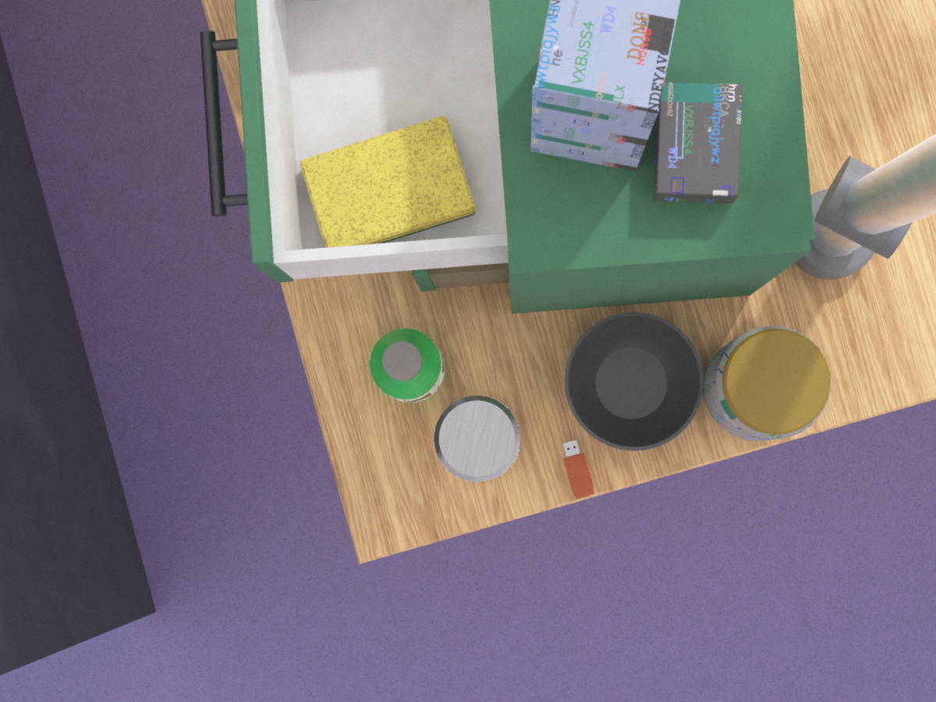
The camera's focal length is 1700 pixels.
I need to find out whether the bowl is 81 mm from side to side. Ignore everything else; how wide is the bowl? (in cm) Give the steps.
Depth ≈ 138.4 cm
Endpoints: (565, 381), (703, 381)
Size in the image = 703 - 565 = 138 px
Physical size = depth × size in the image / focal length = 138.4 × 138 / 1700 = 11.2 cm
